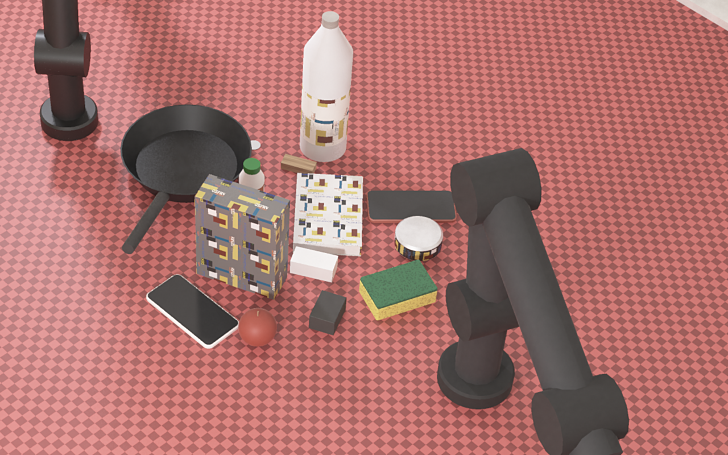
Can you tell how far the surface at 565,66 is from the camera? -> 3.17 m
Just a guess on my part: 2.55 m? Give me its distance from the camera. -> 3.17 m
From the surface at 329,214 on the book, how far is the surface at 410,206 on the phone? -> 0.16 m
